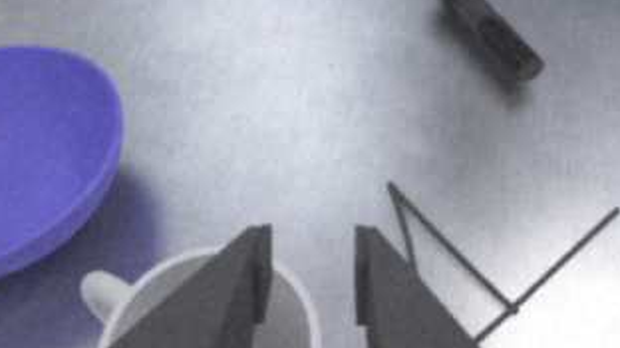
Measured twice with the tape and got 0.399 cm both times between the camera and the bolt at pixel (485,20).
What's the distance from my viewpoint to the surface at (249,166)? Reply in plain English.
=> The depth is 0.363 m.
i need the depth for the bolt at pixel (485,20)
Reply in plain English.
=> It looks closer to 0.399 m, so I'd double-check that 0.399 cm.
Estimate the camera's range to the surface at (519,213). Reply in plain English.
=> Maybe 0.335 m.
